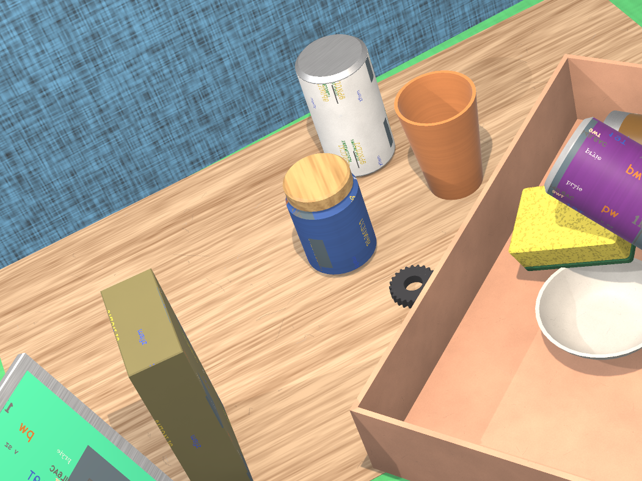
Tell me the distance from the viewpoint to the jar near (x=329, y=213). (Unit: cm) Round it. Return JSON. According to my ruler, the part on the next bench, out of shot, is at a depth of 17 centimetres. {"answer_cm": 105}
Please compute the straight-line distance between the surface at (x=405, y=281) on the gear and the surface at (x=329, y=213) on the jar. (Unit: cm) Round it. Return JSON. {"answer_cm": 9}
